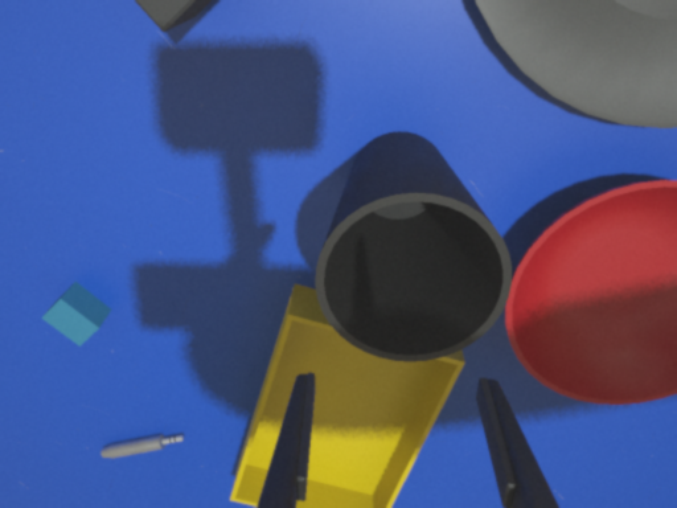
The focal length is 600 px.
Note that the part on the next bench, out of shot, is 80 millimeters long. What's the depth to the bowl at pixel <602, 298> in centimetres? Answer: Roughly 32 cm from the viewpoint.
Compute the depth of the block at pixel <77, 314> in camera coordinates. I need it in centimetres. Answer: Looks like 32 cm.
